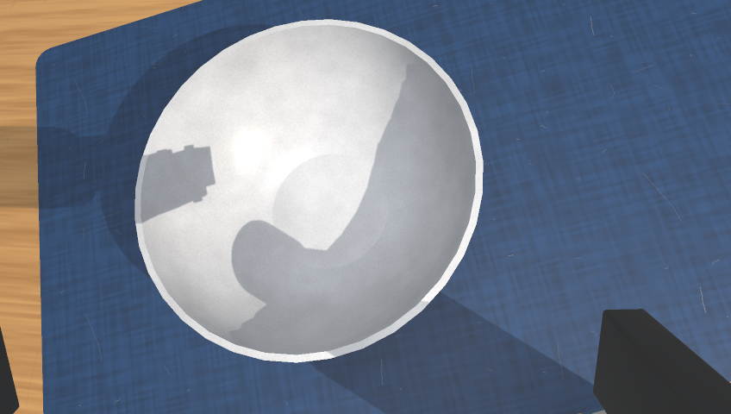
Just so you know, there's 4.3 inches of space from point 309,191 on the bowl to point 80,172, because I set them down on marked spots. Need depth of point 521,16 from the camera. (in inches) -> 9.2 inches
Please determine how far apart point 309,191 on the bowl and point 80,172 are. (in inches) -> 4.3 inches
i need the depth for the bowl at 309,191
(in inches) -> 8.9 inches
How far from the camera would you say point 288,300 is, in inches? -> 8.2 inches
